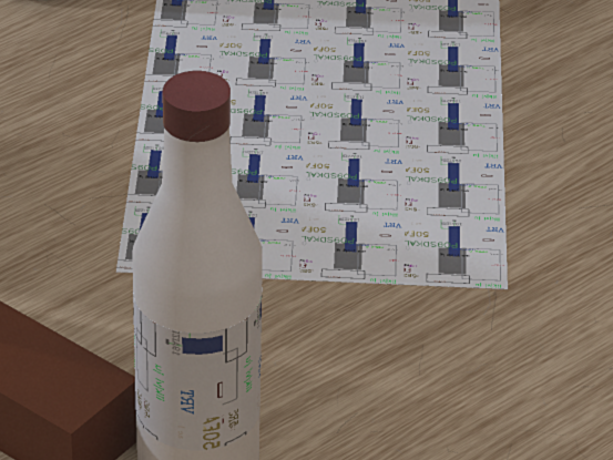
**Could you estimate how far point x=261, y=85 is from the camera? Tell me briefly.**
The range from the camera to point x=261, y=85 is 153.6 centimeters.

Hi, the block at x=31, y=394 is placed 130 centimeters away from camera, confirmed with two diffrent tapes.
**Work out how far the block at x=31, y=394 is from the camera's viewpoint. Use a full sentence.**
Relative to the camera, the block at x=31, y=394 sits at a depth of 130 centimeters.

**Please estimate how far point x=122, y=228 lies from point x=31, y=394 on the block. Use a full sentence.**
As the crow flies, point x=31, y=394 on the block to point x=122, y=228 is 18.8 centimeters.

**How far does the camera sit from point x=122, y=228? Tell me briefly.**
Point x=122, y=228 is at a depth of 146.6 centimeters.

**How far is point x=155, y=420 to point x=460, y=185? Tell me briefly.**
The straight-line distance between point x=155, y=420 and point x=460, y=185 is 30.5 centimeters.

